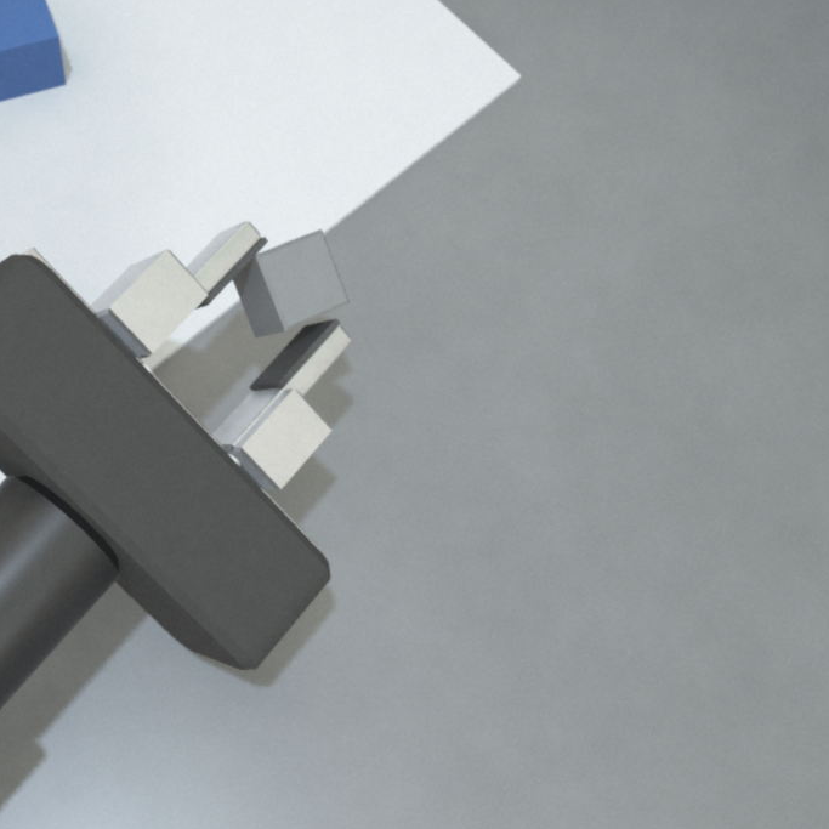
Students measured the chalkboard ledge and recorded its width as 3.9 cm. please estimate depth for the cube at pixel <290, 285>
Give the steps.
Actual size ≈ 3.0 cm
Edge pixels: (242, 304), (335, 266)
Size in the image = √((335 - 242)² + (304 - 266)²) = 100 px
Focal length ≈ 1250 px
Depth = focal length × actual size / size in the image = 1250 × 3.0 / 100 = 37.5 cm
